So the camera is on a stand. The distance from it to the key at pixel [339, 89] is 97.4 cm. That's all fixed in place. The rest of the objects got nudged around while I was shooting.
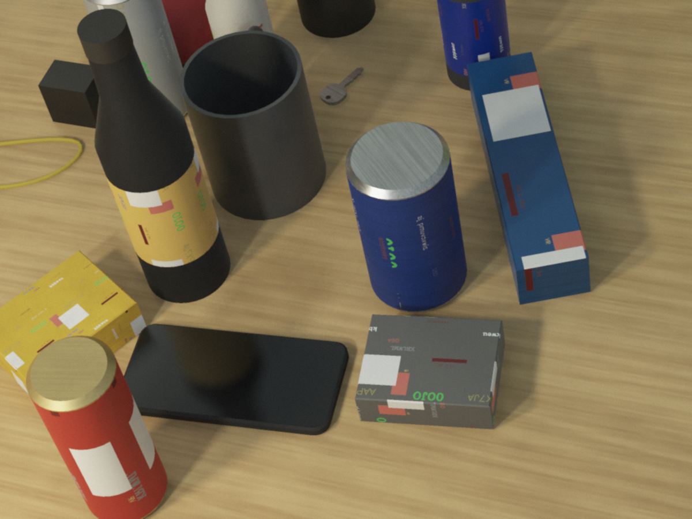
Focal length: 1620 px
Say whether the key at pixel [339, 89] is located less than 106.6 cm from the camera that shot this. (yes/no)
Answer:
Yes.
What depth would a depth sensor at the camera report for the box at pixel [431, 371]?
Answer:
81 cm.
